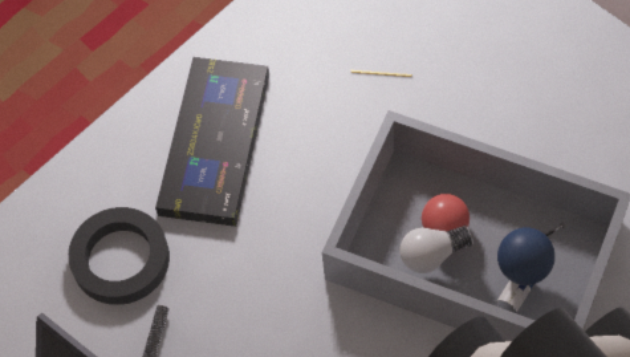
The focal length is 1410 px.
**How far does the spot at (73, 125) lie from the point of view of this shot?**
2.74 m.

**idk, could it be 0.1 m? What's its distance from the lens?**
2.74 m.

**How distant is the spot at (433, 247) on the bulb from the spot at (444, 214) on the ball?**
0.05 m.

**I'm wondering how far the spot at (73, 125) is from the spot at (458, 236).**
1.32 m.

